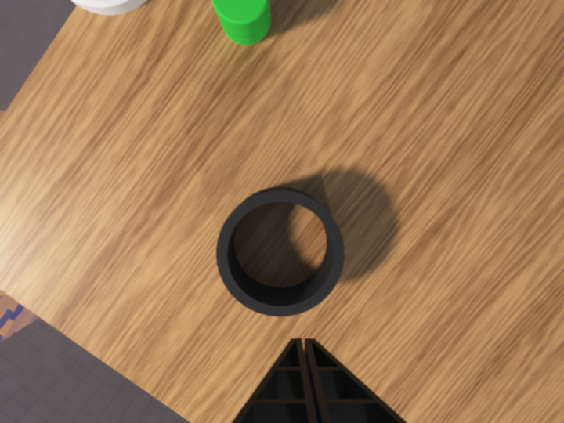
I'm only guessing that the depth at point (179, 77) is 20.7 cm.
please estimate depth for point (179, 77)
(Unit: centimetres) The distance from the camera to point (179, 77) is 34.9 cm.
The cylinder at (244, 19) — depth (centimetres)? The cylinder at (244, 19) is at a depth of 29.1 cm.
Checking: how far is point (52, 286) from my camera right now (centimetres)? Measured from the camera, point (52, 286) is 36.8 cm away.
